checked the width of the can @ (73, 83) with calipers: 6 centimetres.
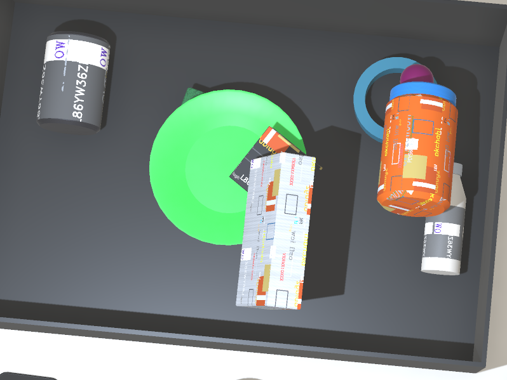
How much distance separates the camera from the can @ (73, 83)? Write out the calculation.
Real span: about 6.0 cm (as stated)
Edge pixels: (42, 79), (104, 86)
Span in the image = sqrt((104 - 42)^2 + (86 - 79)^2) = 62 px
Focal length: about 1550 px
Distance = focal length * real span / span in the image = 1550 * 6.0 / 62 = 150.0 cm
